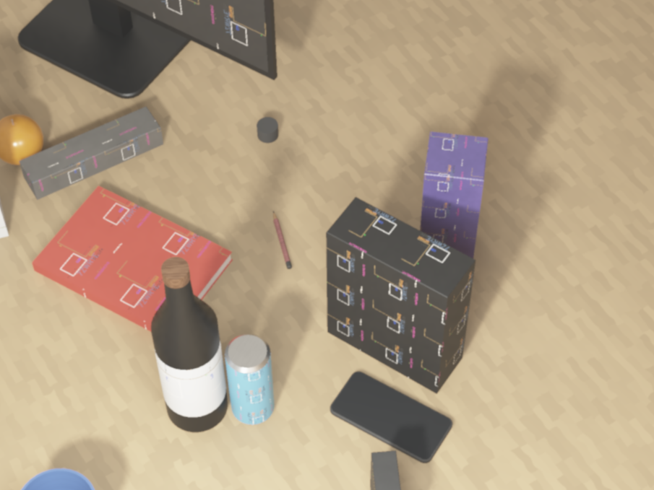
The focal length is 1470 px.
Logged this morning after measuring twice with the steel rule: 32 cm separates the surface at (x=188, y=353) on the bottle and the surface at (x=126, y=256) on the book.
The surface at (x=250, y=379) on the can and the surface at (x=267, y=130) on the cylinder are 46 cm apart.
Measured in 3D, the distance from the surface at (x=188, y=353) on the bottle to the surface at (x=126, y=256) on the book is 32 cm.
